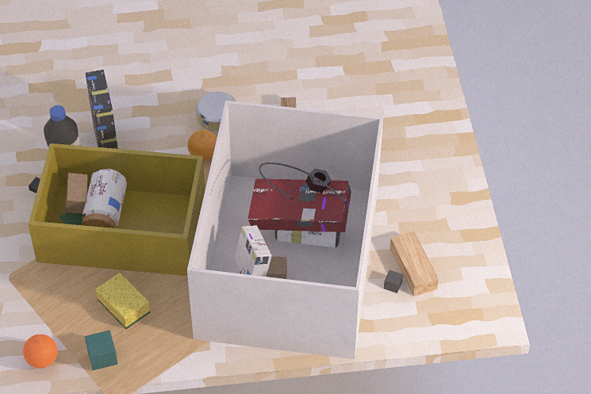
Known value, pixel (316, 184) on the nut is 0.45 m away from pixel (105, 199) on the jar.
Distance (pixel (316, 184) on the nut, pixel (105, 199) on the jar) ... 0.45 m
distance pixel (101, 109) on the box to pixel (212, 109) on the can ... 0.3 m
